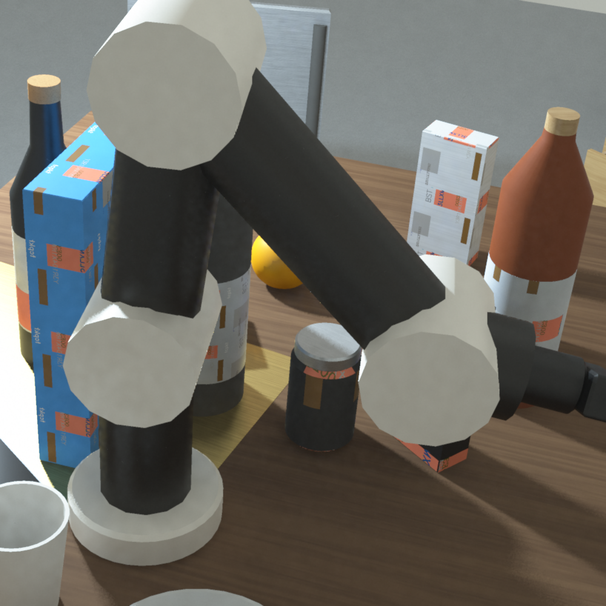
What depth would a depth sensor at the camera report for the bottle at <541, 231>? Depth: 107.9 centimetres.
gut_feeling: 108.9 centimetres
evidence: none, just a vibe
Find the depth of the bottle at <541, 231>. Roughly 107.9 centimetres from the viewpoint.
